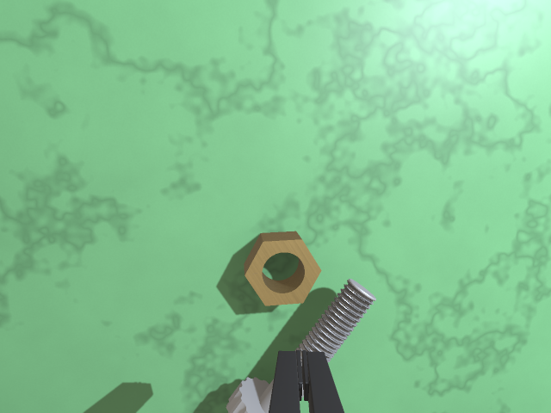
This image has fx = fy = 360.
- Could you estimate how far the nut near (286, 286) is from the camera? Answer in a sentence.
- The nut near (286, 286) is at a depth of 0.216 m.
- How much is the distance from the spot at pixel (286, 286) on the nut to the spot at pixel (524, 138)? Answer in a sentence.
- Measured point to point, the spot at pixel (286, 286) on the nut and the spot at pixel (524, 138) are 0.179 m apart.
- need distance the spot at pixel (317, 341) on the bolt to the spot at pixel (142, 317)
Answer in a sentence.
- The distance from the spot at pixel (317, 341) on the bolt to the spot at pixel (142, 317) is 0.108 m.
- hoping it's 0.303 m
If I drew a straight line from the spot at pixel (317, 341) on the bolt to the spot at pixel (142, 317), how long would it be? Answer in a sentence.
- Measured point to point, the spot at pixel (317, 341) on the bolt and the spot at pixel (142, 317) are 0.108 m apart.
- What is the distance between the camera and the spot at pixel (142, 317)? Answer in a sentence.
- The range from the camera to the spot at pixel (142, 317) is 0.222 m.
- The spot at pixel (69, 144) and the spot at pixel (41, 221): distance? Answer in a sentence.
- Going straight from the spot at pixel (69, 144) to the spot at pixel (41, 221) covers 0.048 m.
